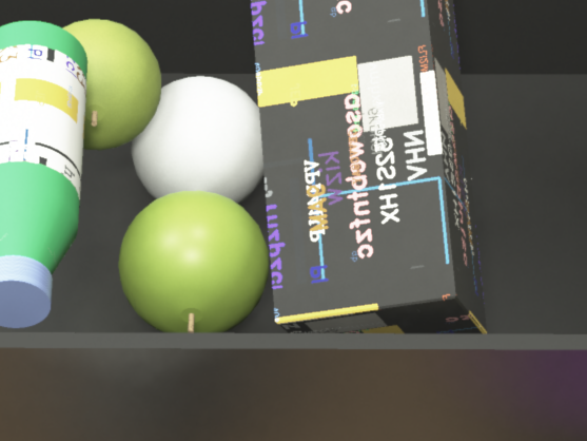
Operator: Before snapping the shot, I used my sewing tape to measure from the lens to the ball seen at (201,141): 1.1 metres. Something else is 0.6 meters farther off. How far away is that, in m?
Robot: 1.7 meters
